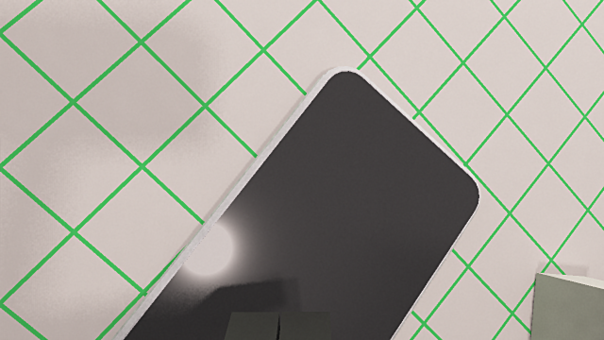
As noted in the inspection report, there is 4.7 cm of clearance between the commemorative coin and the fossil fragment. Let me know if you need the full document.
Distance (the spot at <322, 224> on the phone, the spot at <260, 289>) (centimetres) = 2.8
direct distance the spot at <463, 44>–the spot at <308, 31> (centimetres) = 6.1
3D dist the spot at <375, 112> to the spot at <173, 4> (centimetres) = 7.3
